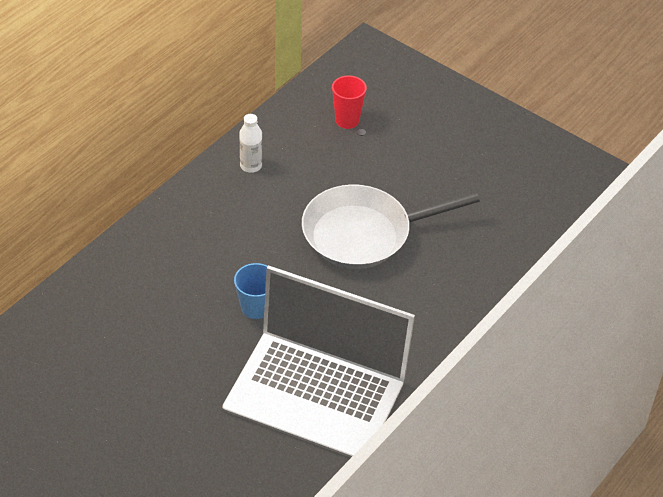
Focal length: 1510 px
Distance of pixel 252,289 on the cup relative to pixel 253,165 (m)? 0.38
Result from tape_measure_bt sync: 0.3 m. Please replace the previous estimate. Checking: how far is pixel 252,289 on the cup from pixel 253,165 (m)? 0.3
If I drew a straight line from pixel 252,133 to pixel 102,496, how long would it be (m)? 0.75
